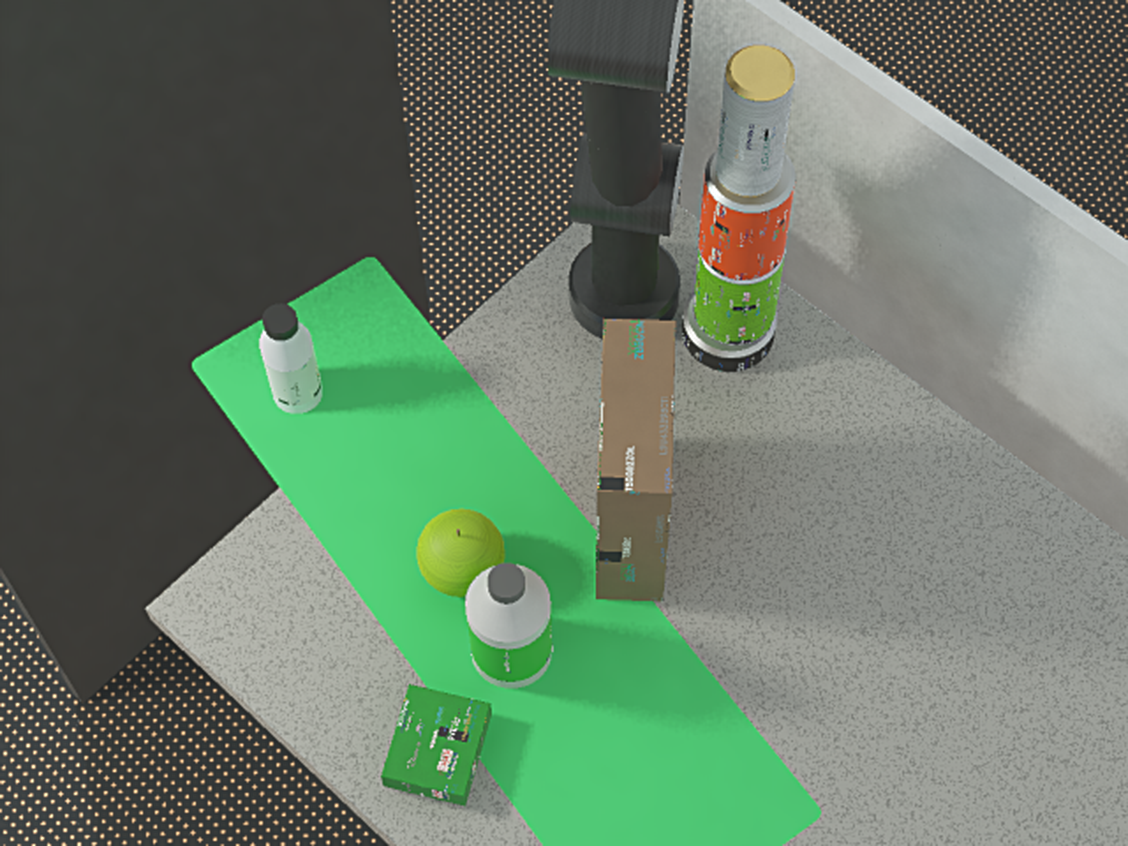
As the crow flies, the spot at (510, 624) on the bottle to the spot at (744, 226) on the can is 0.38 m.
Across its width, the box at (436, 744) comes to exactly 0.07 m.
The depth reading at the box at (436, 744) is 1.64 m.
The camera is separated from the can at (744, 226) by 1.64 m.
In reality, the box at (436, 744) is 0.07 m wide.
